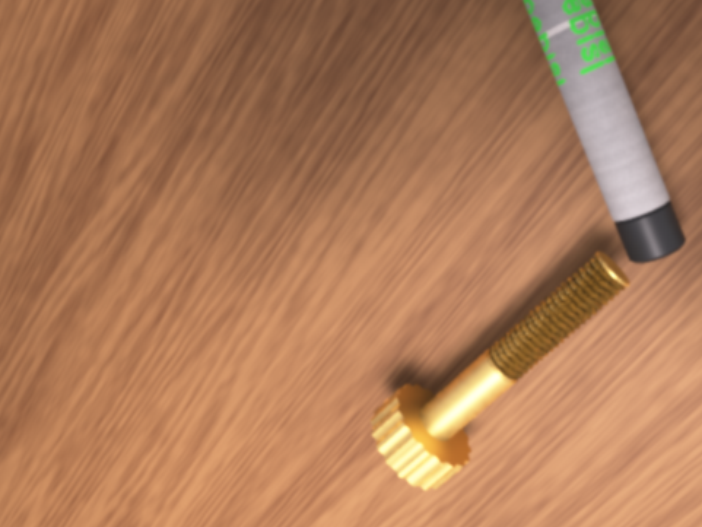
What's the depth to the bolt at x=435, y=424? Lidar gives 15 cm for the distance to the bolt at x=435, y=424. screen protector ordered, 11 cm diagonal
15 cm.
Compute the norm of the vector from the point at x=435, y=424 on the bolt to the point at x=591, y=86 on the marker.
Around 7.1 cm.
